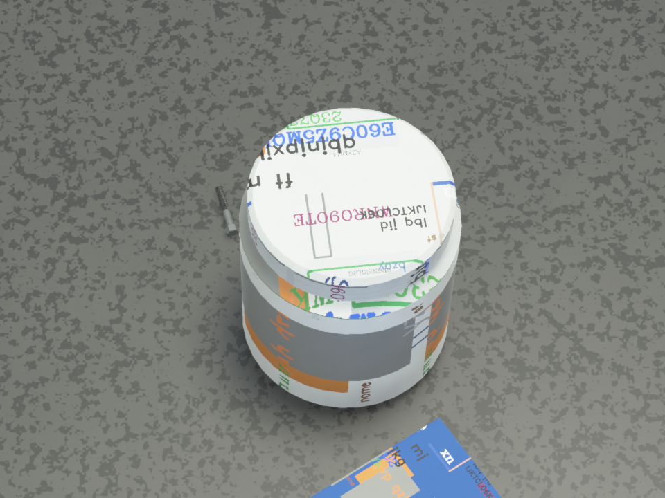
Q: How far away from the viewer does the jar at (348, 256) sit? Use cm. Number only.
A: 72.1
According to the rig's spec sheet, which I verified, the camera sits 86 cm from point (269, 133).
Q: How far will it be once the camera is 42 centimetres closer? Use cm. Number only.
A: 44
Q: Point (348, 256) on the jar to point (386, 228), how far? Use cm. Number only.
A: 1.8
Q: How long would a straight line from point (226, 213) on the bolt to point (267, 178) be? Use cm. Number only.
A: 10.5
